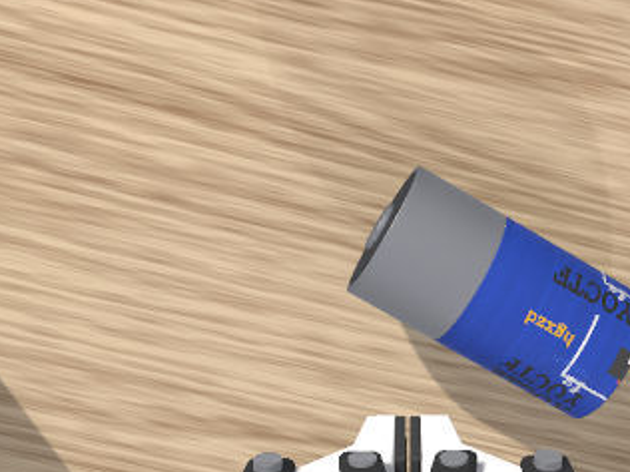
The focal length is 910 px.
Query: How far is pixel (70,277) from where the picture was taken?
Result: 0.239 metres
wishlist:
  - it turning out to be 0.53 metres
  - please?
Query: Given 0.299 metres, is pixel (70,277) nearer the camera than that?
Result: yep
